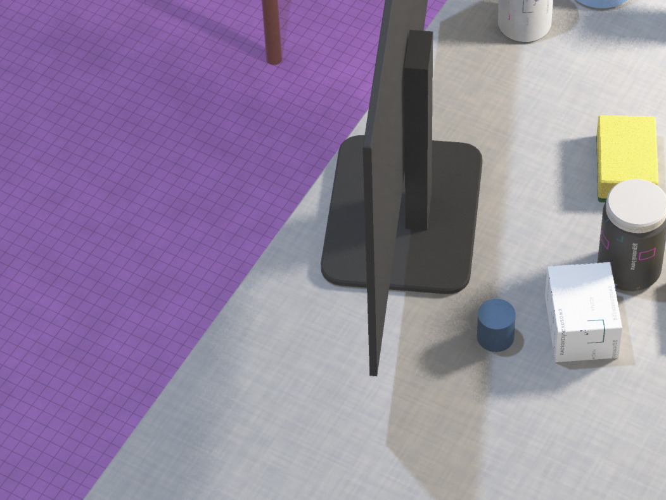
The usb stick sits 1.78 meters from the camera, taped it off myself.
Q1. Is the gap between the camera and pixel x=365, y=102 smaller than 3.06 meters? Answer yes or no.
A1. no

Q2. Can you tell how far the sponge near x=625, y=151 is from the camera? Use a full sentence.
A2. Relative to the camera, the sponge near x=625, y=151 sits at a depth of 2.52 meters.

